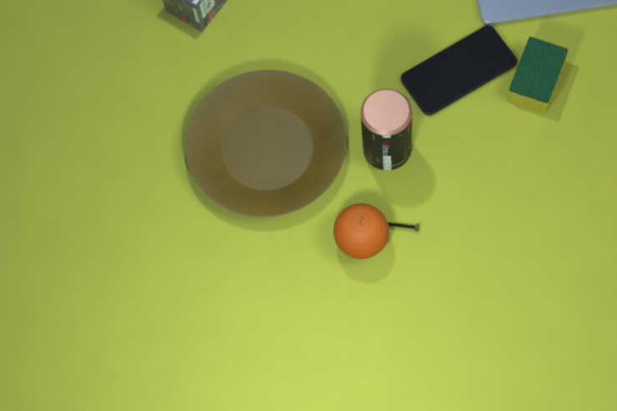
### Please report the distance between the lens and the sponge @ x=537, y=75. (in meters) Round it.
1.9 m

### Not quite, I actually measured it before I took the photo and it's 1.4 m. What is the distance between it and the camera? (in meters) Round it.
1.4 m

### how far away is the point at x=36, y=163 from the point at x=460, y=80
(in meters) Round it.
0.4 m

